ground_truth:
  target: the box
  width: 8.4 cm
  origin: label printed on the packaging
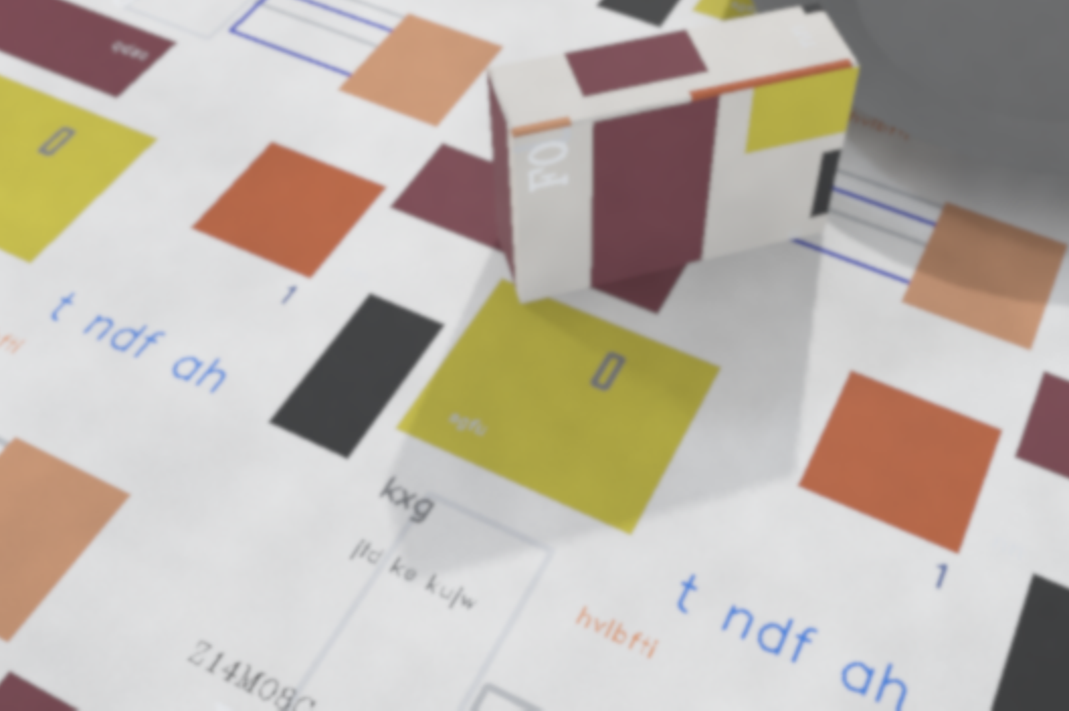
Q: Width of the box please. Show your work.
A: Physical size ~ 8.4 cm (your figure)
No estimate is needed, so the answer is 8.4 cm.
